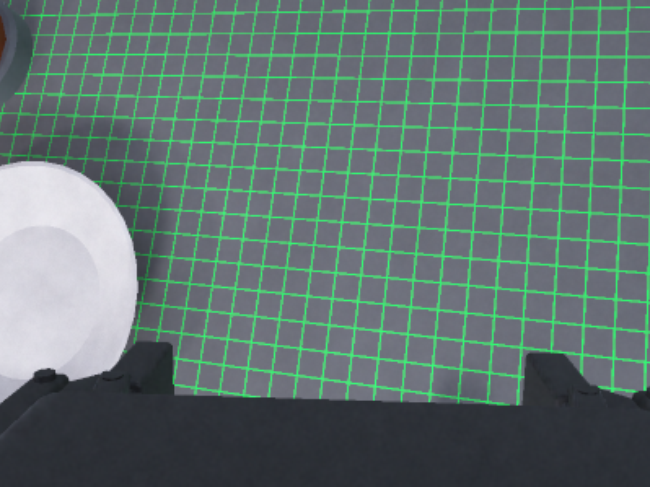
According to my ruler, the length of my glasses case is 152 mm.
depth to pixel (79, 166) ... 454 mm
